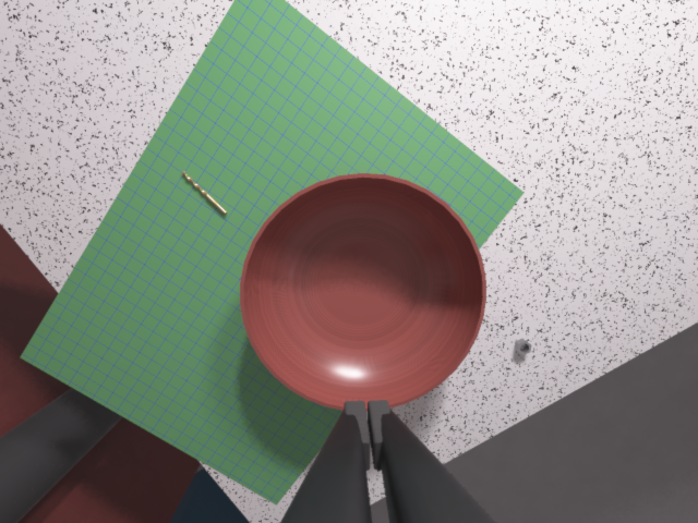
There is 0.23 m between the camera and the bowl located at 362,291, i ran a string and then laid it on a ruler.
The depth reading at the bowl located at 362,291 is 0.23 m.
